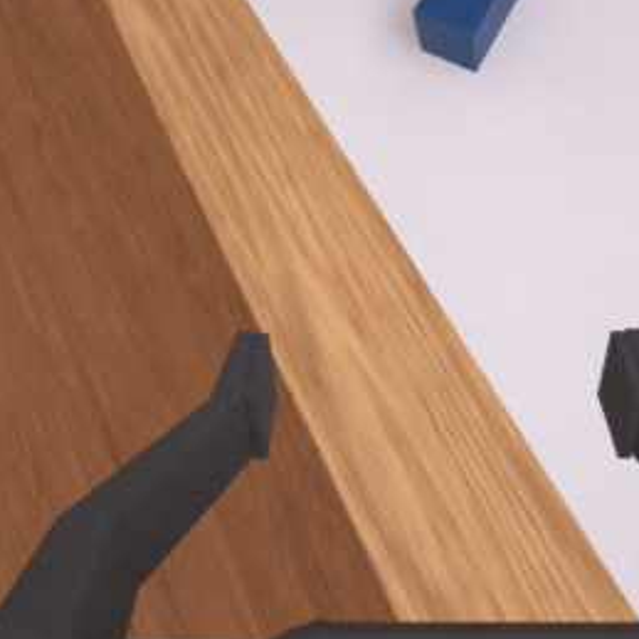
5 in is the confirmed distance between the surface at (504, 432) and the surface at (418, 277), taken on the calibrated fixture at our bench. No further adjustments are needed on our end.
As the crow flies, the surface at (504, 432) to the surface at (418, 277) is 5 in.
